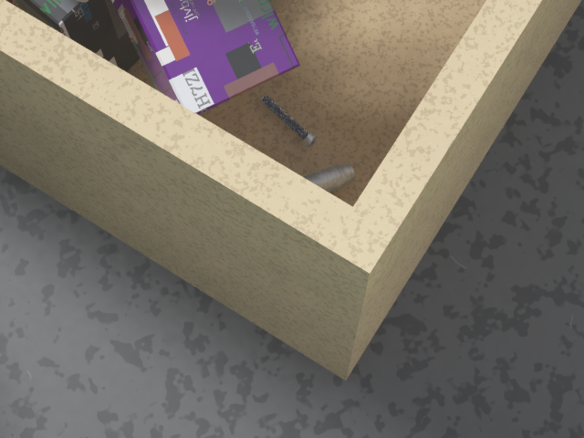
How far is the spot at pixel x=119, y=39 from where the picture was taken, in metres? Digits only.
0.449
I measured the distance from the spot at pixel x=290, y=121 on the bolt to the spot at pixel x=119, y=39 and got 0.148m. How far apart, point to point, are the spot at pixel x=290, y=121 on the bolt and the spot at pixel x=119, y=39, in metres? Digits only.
0.148
